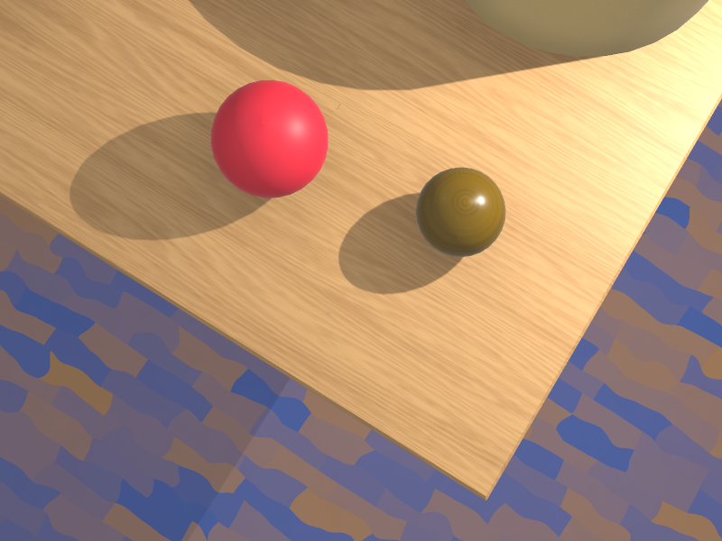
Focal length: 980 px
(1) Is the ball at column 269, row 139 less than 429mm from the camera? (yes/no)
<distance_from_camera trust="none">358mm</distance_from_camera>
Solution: No
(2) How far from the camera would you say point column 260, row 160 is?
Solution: 528mm
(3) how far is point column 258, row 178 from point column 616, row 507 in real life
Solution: 971mm
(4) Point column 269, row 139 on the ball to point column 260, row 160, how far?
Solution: 13mm
